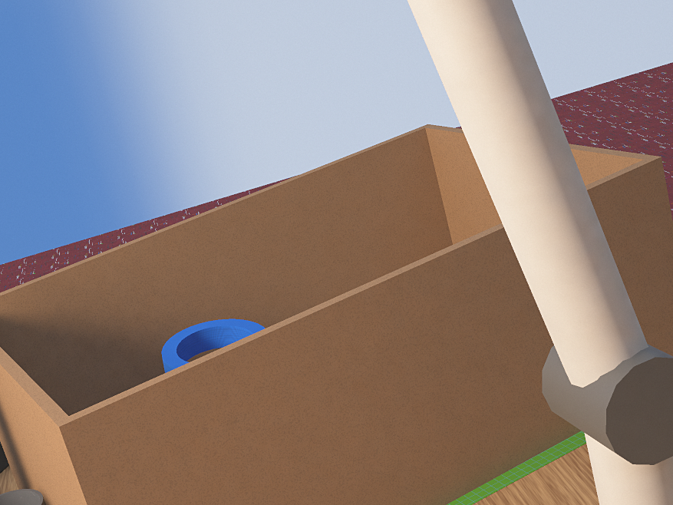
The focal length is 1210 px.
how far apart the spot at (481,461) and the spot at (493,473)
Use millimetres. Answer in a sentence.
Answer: The direct distance between the spot at (481,461) and the spot at (493,473) works out to 20 mm.
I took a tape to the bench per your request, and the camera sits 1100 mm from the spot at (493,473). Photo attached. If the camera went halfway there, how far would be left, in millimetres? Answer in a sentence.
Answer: Going by the figure you gave, it's 550 mm.
